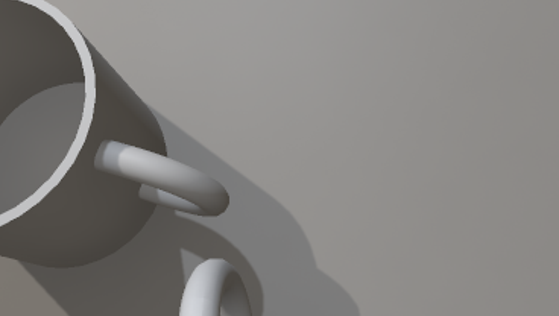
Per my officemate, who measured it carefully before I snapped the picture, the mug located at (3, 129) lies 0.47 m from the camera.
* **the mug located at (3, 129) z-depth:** 0.47 m
